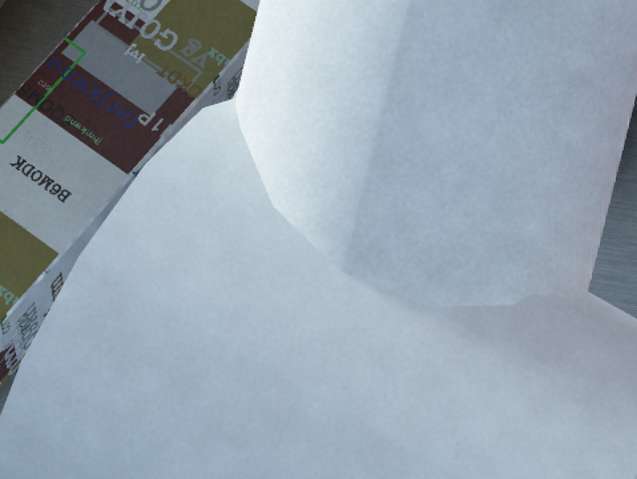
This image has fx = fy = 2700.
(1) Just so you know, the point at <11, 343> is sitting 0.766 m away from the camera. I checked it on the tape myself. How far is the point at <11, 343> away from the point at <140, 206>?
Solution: 0.376 m
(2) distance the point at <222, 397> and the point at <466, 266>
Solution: 0.041 m
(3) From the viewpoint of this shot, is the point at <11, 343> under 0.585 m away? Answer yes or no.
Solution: no
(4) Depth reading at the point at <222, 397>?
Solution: 0.388 m
